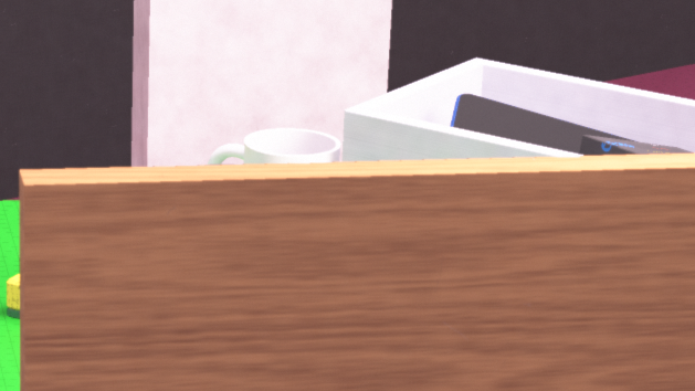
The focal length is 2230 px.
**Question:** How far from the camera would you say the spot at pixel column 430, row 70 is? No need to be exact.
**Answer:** 5.5 m

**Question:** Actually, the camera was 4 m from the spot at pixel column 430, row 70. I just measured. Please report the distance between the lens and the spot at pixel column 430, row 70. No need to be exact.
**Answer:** 4 m

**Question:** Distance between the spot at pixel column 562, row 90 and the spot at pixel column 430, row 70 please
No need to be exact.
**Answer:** 2.7 m

